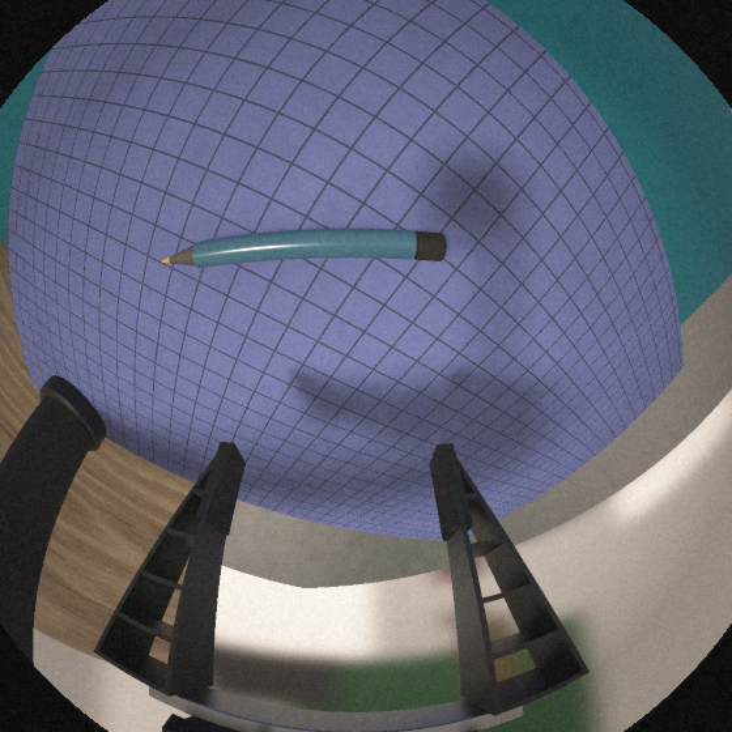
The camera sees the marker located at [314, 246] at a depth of 10 centimetres.
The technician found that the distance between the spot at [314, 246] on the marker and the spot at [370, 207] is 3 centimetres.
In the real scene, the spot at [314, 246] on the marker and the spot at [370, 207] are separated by 3 centimetres, point to point.
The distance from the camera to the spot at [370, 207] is 10 centimetres.
